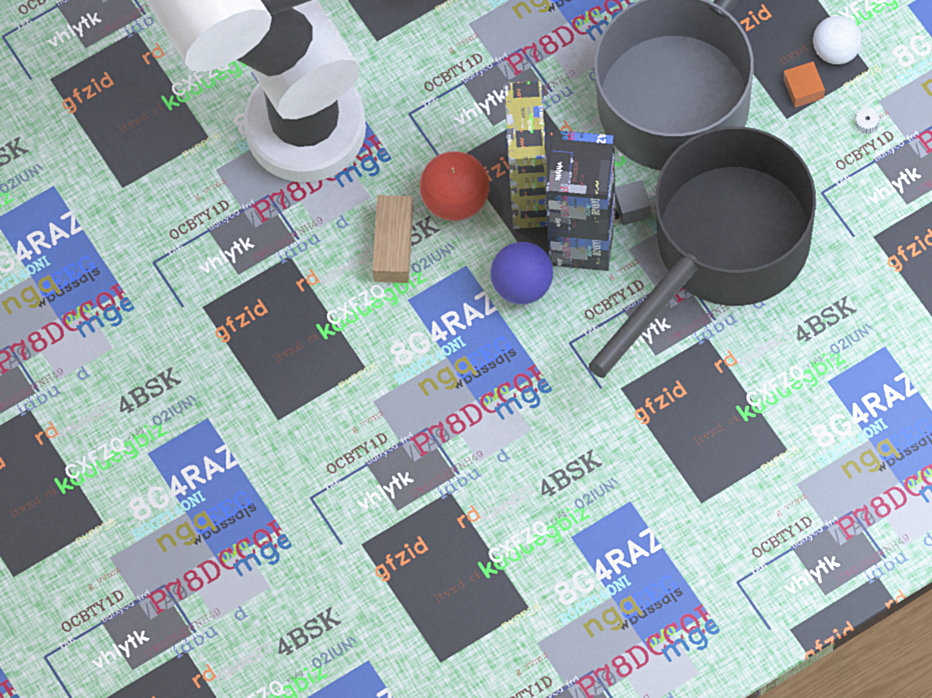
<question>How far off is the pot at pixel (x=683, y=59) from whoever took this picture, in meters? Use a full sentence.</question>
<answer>In camera coordinates, the pot at pixel (x=683, y=59) has a depth of 5.31 m.</answer>
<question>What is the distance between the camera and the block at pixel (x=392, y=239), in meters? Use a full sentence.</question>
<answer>The block at pixel (x=392, y=239) has a depth from the camera of 5.2 m.</answer>
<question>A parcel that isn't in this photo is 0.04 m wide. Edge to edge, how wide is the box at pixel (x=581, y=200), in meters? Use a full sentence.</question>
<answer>For the box at pixel (x=581, y=200), the width is 0.07 m.</answer>
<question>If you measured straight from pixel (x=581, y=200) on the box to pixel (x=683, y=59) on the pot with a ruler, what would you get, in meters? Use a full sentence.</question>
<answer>A straight line from pixel (x=581, y=200) on the box to pixel (x=683, y=59) on the pot would be 0.32 m long.</answer>
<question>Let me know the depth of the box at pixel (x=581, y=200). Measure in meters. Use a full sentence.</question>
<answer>The box at pixel (x=581, y=200) is at a depth of 5.05 m.</answer>
